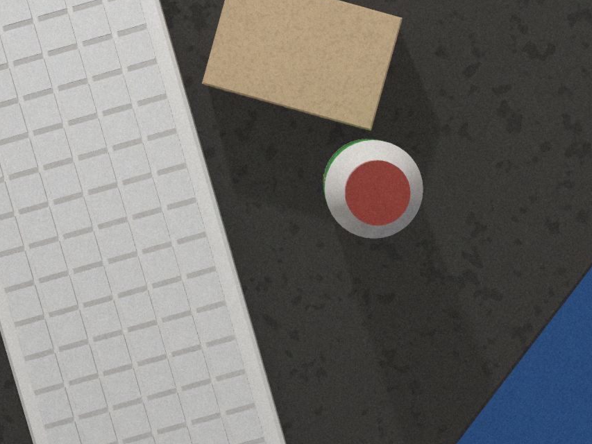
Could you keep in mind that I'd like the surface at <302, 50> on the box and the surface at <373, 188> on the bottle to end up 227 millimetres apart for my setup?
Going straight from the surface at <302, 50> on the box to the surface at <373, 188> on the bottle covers 110 millimetres.
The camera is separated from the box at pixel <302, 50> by 807 millimetres.
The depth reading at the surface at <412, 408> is 867 millimetres.
